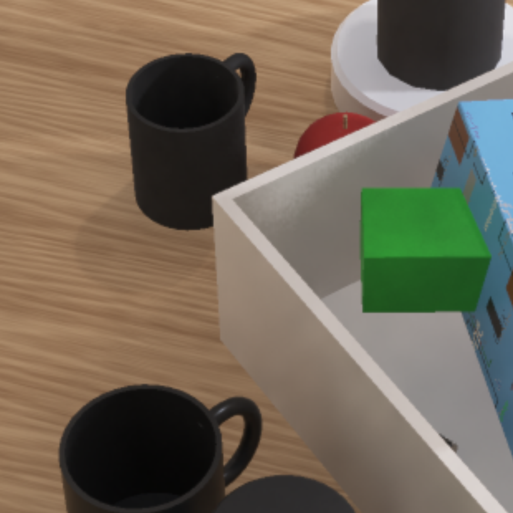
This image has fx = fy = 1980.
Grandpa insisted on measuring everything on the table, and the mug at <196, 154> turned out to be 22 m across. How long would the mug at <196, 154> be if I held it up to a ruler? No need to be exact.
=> around 0.11 m
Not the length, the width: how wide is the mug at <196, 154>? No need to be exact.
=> Roughly 0.07 m. The 22 m figure must have the wrong number or unit.
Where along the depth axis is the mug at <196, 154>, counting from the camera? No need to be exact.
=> around 1.19 m
